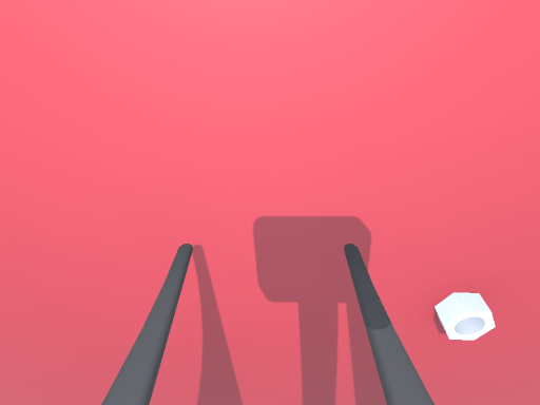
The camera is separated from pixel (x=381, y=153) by 0.108 m.
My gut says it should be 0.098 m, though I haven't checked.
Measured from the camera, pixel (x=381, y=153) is 0.108 m away.
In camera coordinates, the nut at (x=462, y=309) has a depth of 0.137 m.
